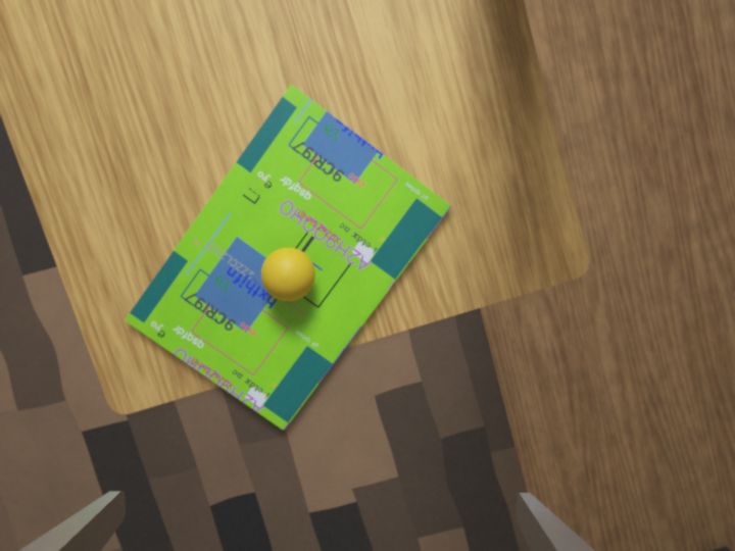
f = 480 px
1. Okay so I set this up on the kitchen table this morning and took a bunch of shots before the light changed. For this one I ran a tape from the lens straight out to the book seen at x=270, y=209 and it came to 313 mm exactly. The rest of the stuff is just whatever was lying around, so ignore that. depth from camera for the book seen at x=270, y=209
313 mm
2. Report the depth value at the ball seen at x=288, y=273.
284 mm
